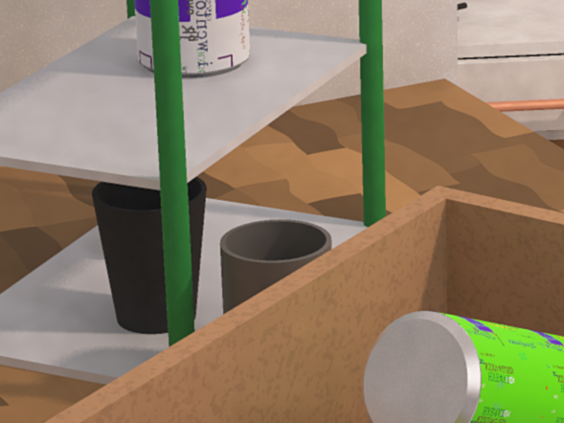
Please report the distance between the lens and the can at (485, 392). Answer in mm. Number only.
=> 1098
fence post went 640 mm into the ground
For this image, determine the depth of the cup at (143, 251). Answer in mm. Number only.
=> 1519
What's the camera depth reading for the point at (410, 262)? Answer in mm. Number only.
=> 1287
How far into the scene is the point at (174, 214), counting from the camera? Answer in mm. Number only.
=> 1422
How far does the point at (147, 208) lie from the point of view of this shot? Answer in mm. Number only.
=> 1575
